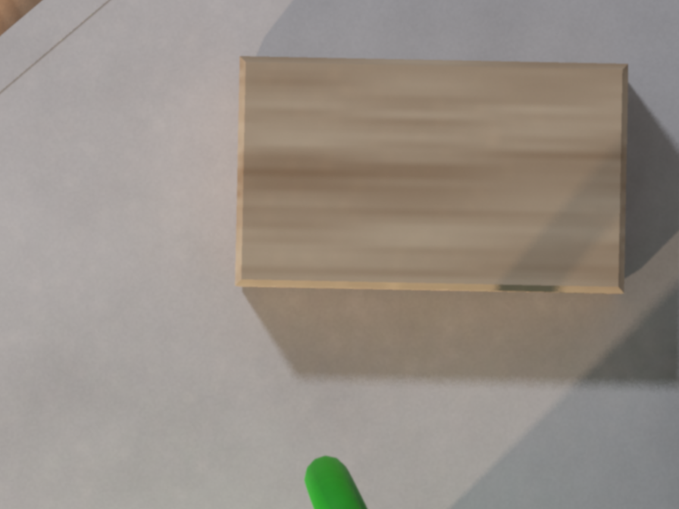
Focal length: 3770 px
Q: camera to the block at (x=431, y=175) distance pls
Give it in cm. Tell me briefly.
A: The block at (x=431, y=175) is at a depth of 88cm.
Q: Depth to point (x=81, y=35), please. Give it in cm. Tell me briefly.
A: Point (x=81, y=35) has a depth from the camera of 91cm.
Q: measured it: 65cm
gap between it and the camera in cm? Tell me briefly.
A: The depth of point (x=81, y=35) is 65cm.
